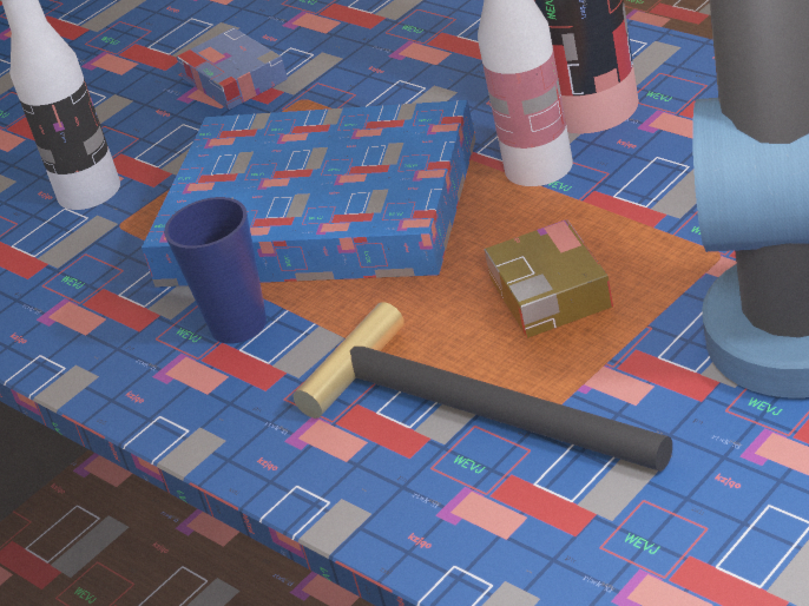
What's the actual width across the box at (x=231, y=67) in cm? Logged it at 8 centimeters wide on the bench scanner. 8 cm
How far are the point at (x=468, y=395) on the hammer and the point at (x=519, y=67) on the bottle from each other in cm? Straight line: 30 cm.
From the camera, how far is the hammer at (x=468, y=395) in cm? It's 130 cm away.
